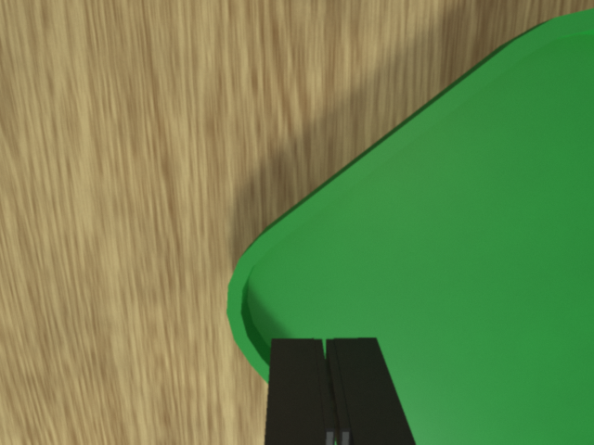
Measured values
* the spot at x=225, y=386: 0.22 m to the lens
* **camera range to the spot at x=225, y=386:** 0.22 m
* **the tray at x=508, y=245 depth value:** 0.178 m
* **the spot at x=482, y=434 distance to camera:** 0.205 m
